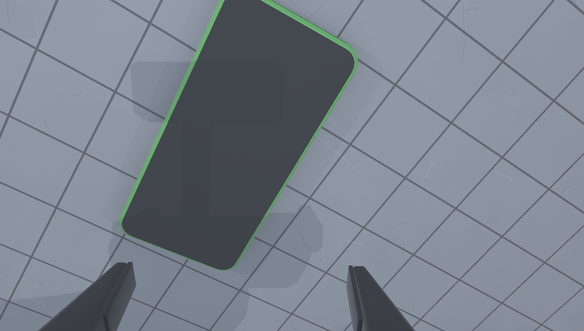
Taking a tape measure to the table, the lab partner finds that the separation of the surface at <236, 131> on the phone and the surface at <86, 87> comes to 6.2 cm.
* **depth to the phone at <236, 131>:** 18.8 cm.
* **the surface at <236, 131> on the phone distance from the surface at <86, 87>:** 6.2 cm.
